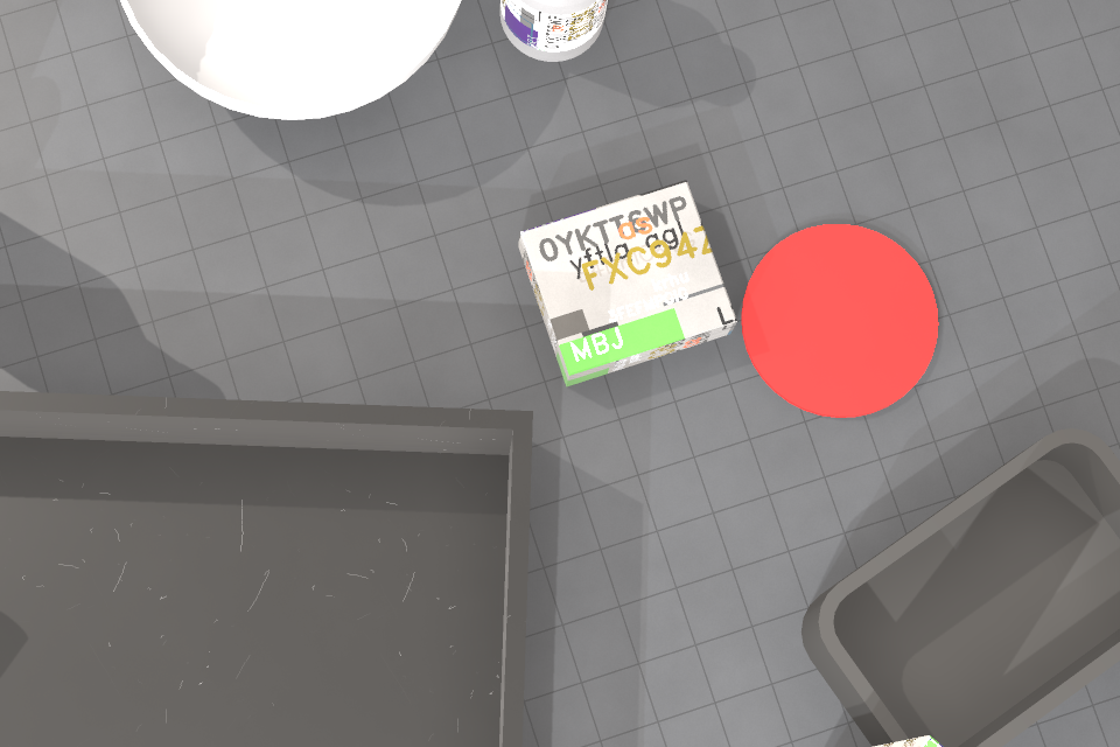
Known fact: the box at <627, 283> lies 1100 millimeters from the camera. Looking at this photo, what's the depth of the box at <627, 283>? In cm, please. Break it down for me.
Depth = 110.0 cm (from the question)
So the depth is 110.0 cm.
